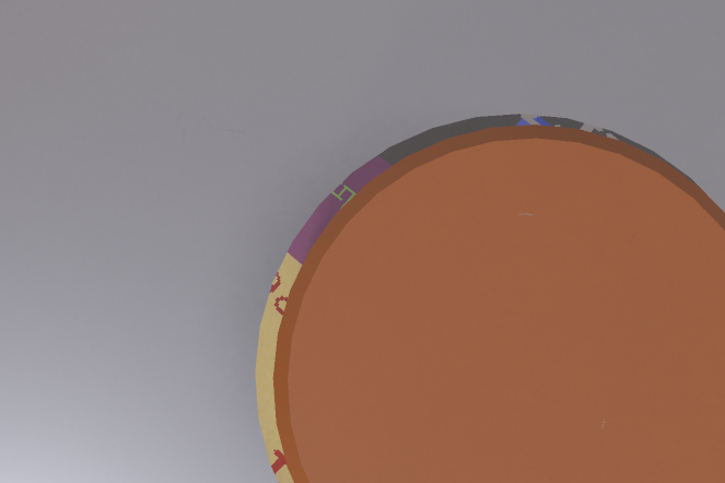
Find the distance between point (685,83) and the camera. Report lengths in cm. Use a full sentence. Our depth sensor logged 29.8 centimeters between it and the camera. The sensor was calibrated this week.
Measured from the camera, point (685,83) is 29.8 centimeters away.

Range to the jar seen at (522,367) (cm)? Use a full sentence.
Measured from the camera, the jar seen at (522,367) is 20.1 centimeters away.

